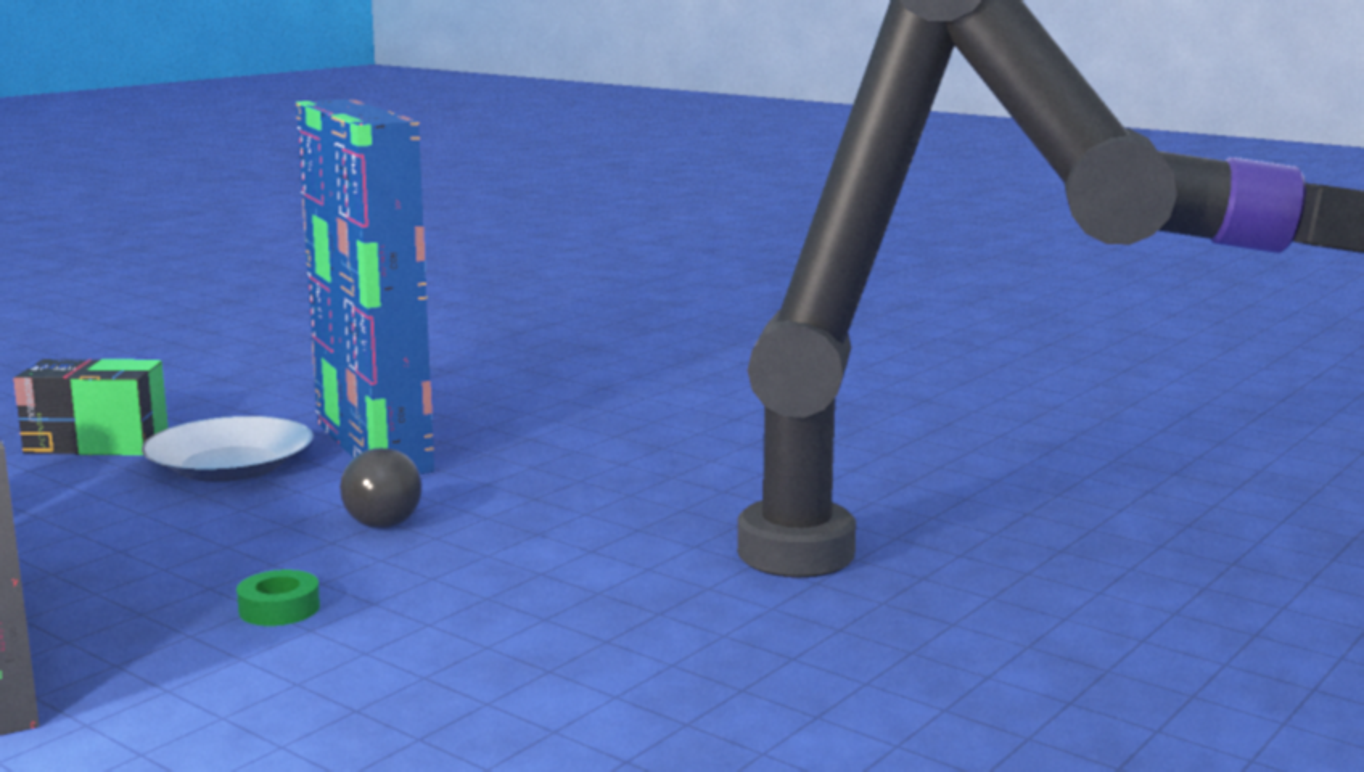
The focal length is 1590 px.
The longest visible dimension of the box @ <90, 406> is 130 millimeters.
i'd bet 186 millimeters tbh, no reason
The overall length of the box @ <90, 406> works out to 130 millimeters.
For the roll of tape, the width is 57 millimeters.
